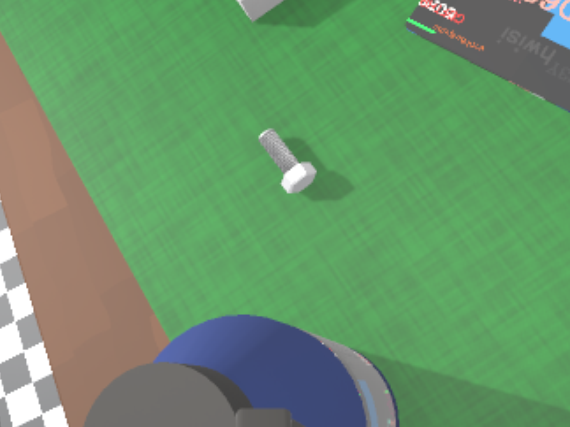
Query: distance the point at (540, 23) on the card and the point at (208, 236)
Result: Approximately 0.157 m
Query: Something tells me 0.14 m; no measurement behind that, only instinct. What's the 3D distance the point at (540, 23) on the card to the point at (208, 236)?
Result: Approximately 0.157 m
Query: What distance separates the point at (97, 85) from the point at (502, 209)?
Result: Approximately 0.186 m
